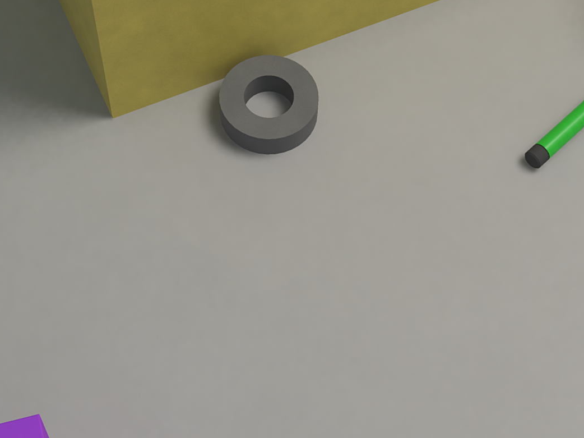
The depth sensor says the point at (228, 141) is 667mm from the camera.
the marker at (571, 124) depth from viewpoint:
664mm.
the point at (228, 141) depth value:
667mm.
